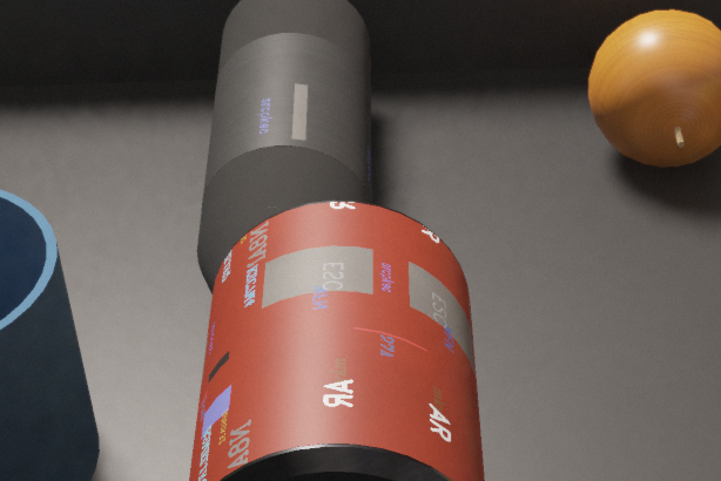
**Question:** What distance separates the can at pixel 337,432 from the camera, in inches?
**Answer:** ~15 in

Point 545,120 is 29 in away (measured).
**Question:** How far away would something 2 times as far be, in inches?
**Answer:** 58 in

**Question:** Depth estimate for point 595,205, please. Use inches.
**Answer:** ~27 in

